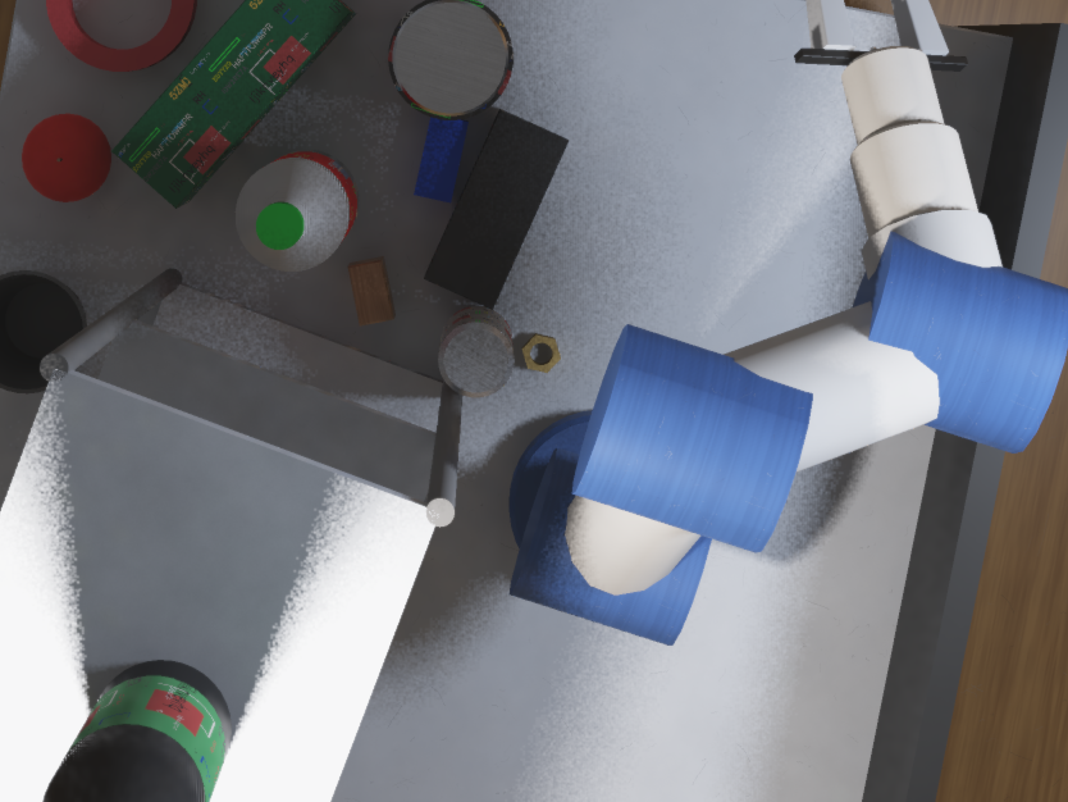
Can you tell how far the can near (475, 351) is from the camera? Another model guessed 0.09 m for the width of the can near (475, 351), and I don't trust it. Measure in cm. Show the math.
Physical span: about 5.1 cm
Opposite edges: (439, 352), (512, 352)
Span in the image = 512 - 439 = 73 px
Focal length: about 2940 px
Depth = focal length * physical span / span in the image = 2940 * 5.1 / 73 = 205.4 cm
